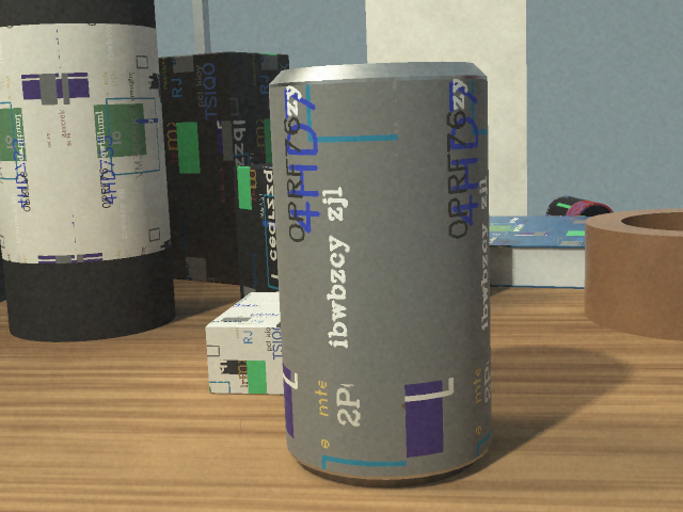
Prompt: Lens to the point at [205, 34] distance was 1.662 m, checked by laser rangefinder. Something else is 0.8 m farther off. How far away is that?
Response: 2.462 m

